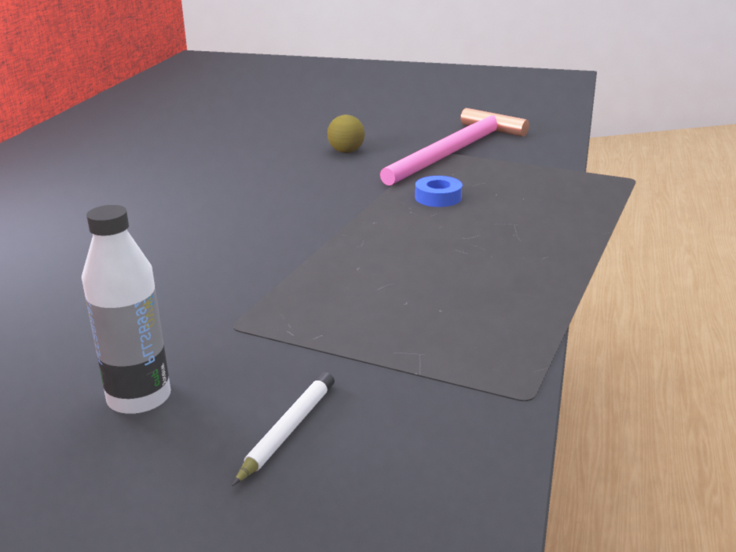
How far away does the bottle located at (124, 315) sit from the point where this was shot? 66 cm.
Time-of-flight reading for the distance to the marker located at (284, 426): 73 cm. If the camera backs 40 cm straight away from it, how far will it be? 113 cm.
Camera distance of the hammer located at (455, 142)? 136.1 cm.
